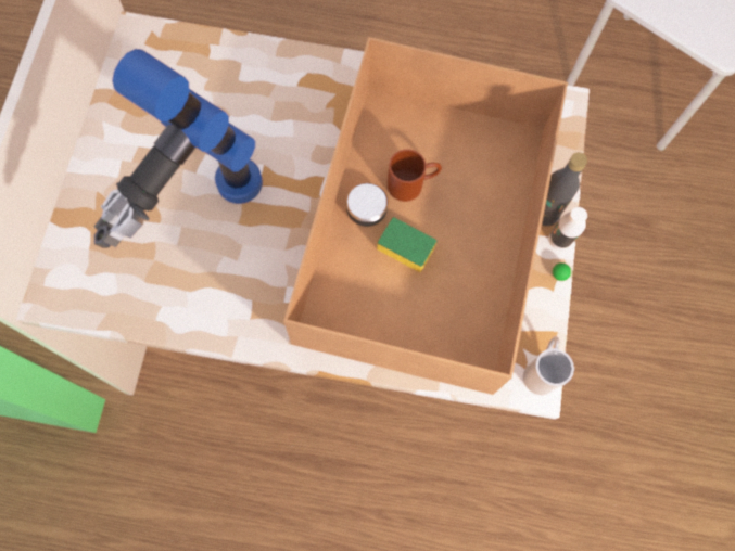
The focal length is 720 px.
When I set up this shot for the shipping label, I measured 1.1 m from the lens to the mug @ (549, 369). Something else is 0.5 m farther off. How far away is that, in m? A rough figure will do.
1.6
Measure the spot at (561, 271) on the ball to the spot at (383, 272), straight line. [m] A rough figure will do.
0.3
